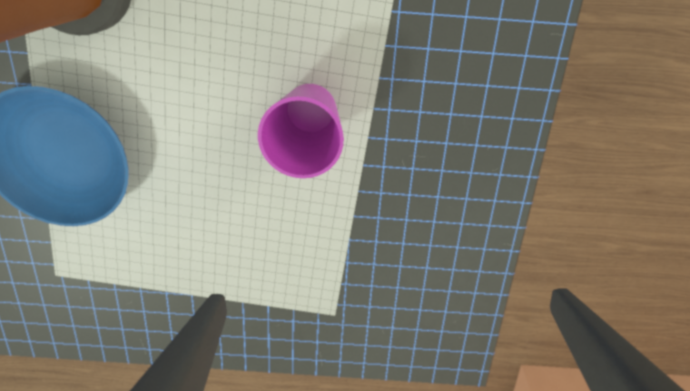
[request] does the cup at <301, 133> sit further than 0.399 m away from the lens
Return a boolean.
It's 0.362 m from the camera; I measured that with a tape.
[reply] False
